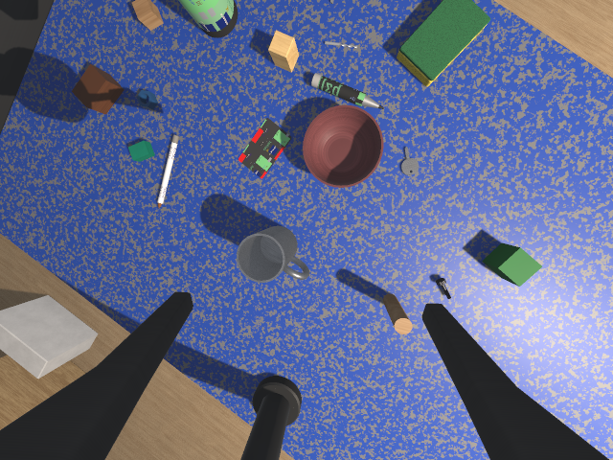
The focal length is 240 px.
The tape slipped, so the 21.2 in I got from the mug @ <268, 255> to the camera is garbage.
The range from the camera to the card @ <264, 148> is 16 in.
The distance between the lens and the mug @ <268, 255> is 16.7 in.
